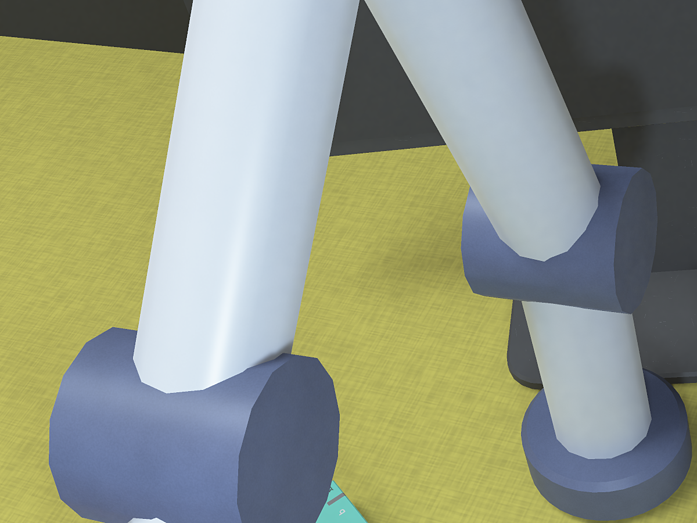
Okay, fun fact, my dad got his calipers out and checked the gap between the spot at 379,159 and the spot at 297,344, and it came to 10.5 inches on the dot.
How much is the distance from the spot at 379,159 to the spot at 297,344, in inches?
10.5
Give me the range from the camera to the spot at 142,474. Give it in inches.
27.3
